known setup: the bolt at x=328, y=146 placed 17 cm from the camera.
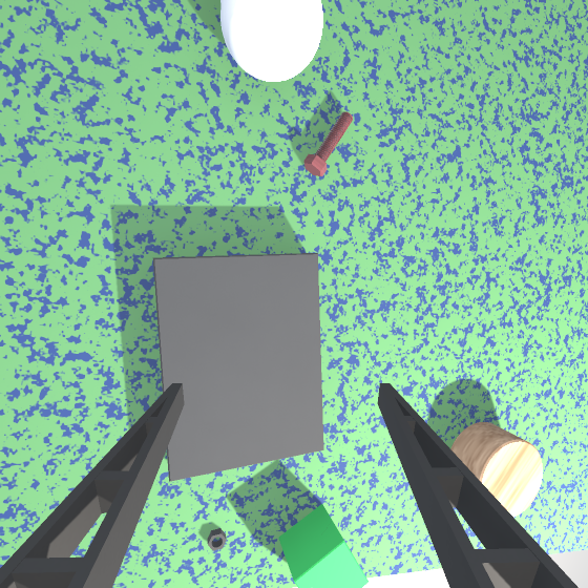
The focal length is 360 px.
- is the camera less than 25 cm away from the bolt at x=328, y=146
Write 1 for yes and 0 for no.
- 1
